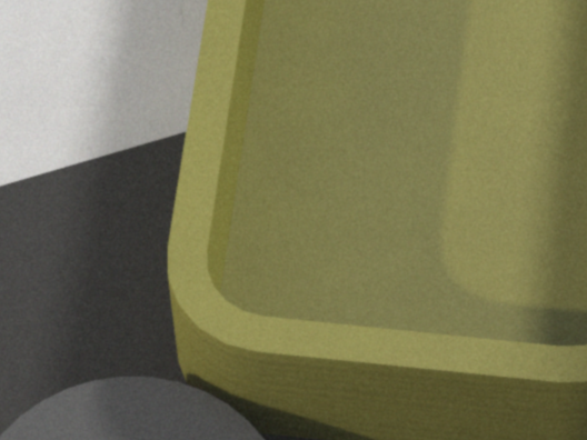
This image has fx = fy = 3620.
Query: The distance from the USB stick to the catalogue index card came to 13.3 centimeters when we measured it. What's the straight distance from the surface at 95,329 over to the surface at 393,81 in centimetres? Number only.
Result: 8.6
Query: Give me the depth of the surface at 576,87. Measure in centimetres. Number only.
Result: 78.5
